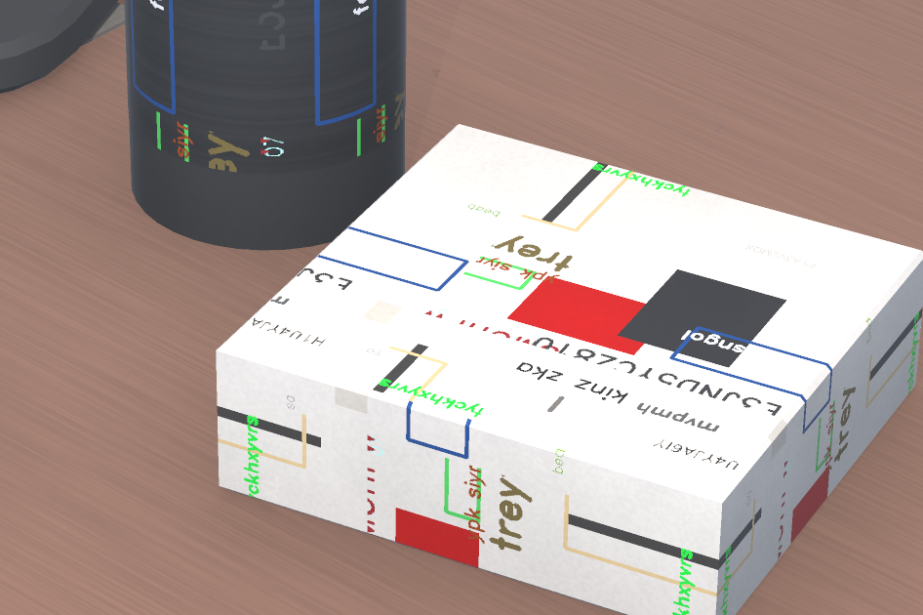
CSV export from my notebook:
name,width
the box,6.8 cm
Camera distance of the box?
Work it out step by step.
True span ≈ 6.8 cm, as given
Edges: (291, 280), (857, 459)
Span in the image = √((857 - 291)² + (459 - 280)²) = 594 px
Focal length ≈ 4090 px
Depth = focal length × true span / span in the image = 4090 × 6.8 / 594 = 46.8 cm
